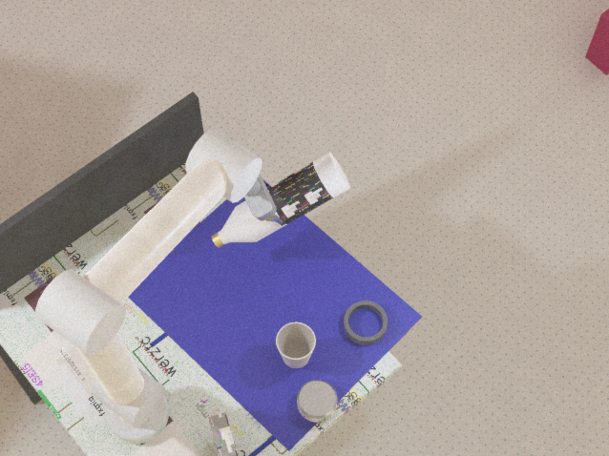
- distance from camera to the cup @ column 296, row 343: 8.2 feet
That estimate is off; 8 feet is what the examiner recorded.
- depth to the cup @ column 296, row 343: 8 feet
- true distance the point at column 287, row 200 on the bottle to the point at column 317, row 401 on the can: 1.4 feet
